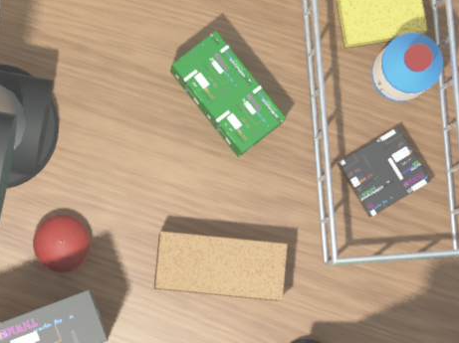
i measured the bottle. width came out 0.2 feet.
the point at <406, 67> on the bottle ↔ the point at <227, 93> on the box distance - 0.6 feet
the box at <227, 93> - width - 0.2 feet
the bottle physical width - 0.2 feet
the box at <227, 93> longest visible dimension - 0.4 feet
